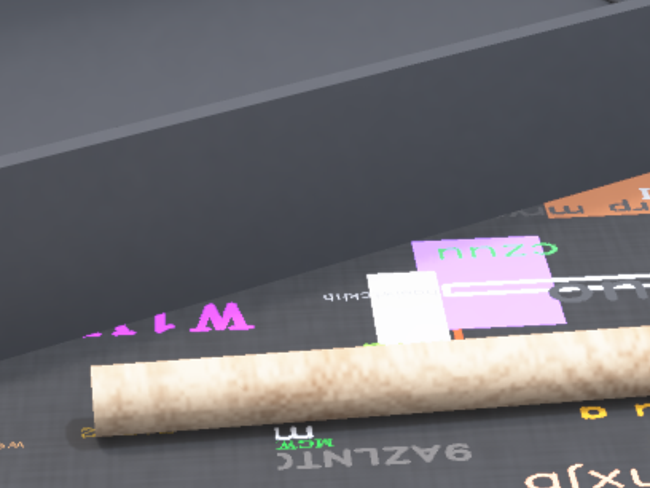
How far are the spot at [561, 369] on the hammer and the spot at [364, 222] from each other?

6.3 in

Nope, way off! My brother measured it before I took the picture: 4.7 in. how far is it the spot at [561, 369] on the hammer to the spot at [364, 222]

4.7 in

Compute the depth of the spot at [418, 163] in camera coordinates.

31.9 in

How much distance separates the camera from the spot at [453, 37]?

38.8 in

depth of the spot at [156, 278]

30.4 in

